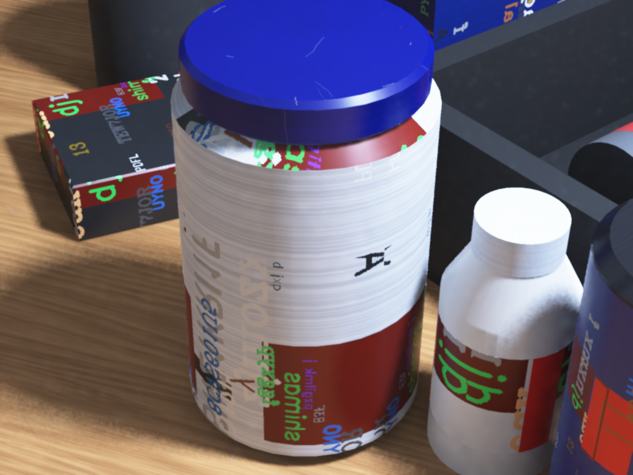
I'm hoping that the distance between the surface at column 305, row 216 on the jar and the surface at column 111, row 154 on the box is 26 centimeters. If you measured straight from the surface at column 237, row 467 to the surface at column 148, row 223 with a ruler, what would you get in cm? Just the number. 14.9
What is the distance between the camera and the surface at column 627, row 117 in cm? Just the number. 60.5
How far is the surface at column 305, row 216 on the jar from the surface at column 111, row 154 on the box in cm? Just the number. 19.3
